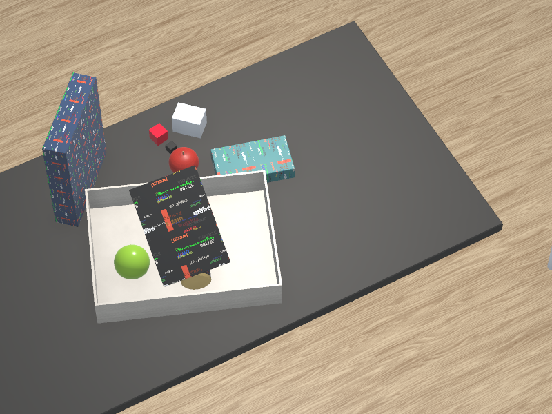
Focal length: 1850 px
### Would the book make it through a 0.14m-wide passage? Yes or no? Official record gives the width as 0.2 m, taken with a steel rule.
No.

